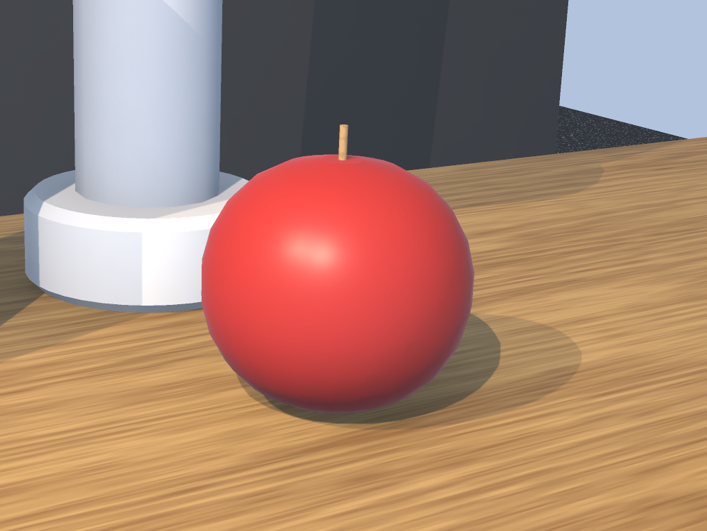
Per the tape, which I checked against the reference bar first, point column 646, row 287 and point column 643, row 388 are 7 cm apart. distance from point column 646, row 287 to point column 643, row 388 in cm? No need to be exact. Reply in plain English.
You said it's 7 cm.
